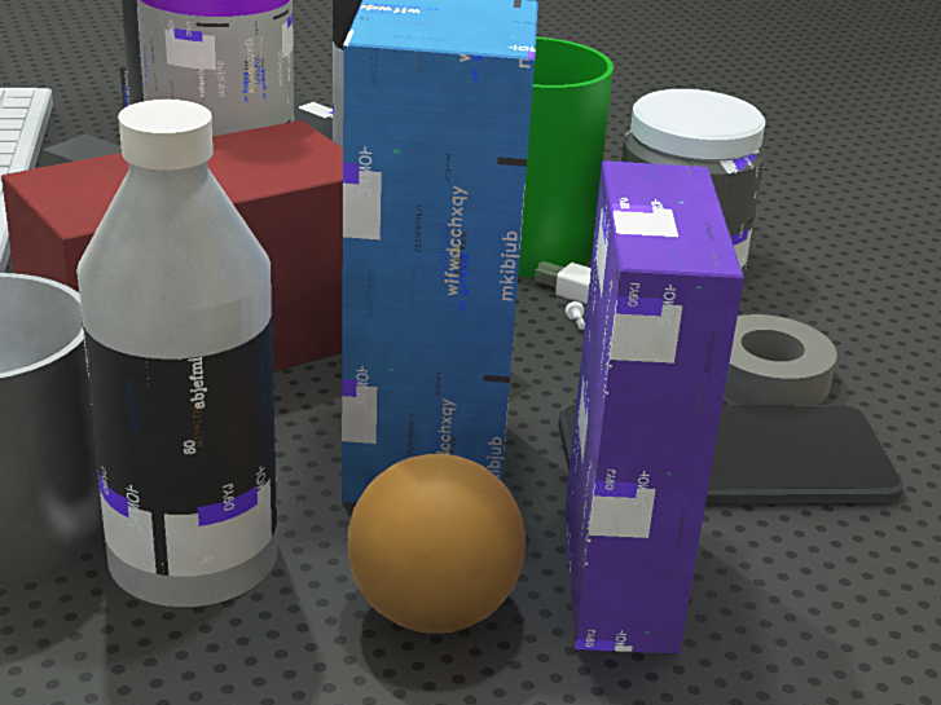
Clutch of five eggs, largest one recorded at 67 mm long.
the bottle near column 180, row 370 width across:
65 mm
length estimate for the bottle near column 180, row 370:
190 mm
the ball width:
65 mm
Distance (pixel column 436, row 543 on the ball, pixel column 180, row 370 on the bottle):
107 mm
